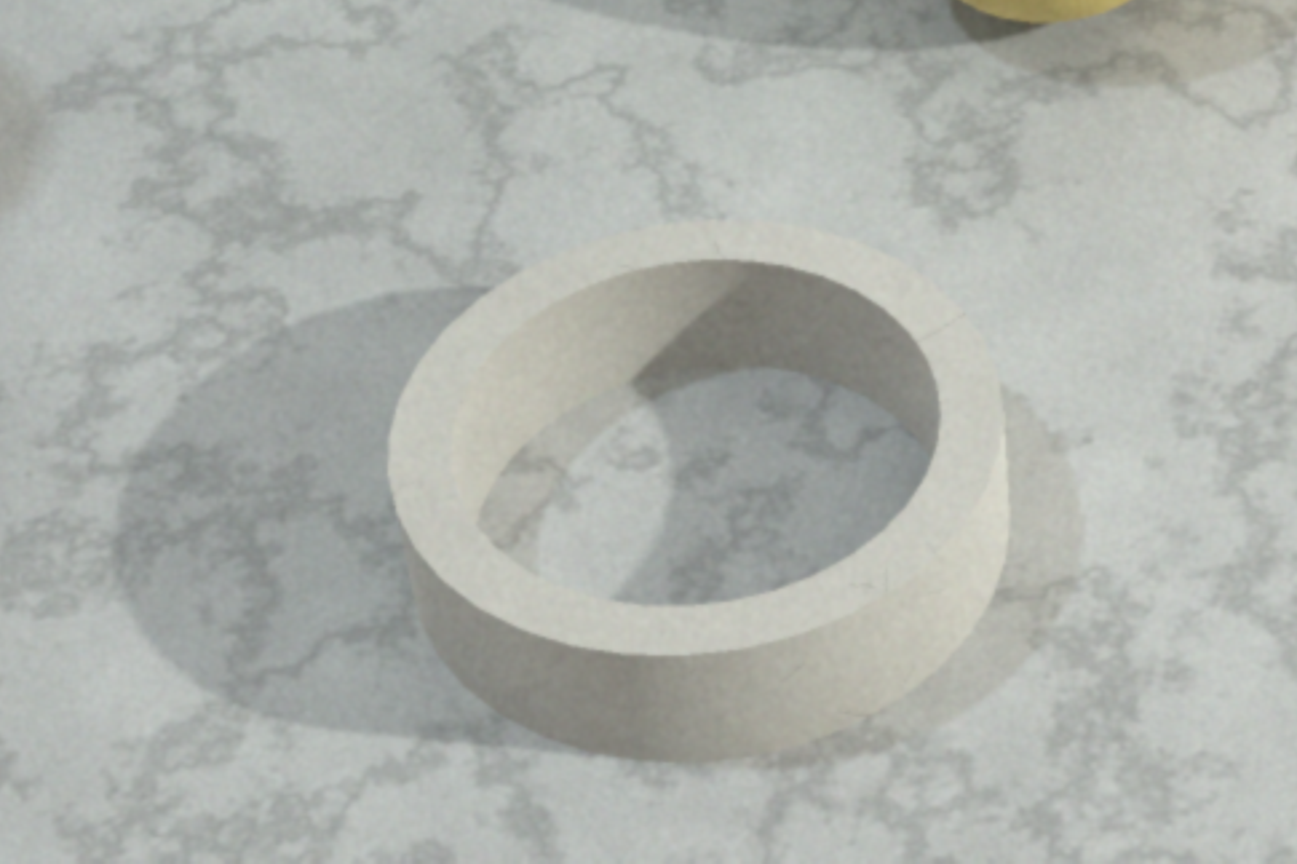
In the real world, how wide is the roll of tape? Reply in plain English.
The span of the roll of tape from edge to edge is 0.092 m.
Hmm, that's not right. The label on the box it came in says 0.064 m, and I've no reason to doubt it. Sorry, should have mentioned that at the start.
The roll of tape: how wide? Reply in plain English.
Measured across, the roll of tape comes to 0.064 m.
